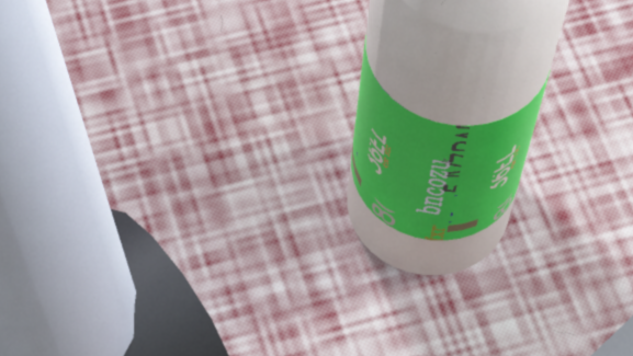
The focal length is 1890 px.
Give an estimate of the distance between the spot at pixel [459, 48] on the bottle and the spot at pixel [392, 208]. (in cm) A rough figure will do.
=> 16cm
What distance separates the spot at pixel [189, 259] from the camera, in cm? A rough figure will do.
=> 100cm
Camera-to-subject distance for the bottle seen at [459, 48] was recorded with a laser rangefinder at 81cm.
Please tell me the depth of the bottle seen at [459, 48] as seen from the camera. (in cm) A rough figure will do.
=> 81cm
